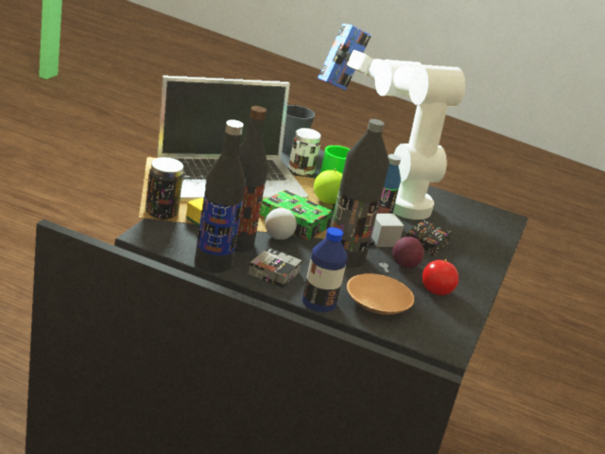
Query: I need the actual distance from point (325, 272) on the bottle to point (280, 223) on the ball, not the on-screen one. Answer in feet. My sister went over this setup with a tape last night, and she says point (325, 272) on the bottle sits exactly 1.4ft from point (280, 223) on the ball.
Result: 1.4ft
